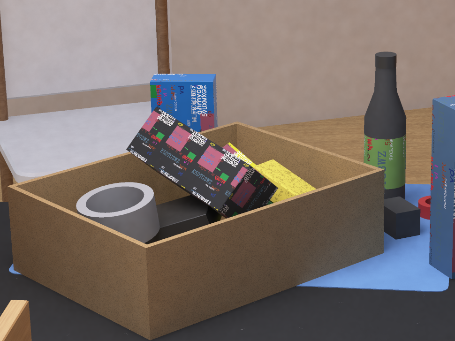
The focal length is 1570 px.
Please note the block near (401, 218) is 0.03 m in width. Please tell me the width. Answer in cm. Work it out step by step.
Physical size = 3.0 cm (your figure)
So the width is 3.0 cm.
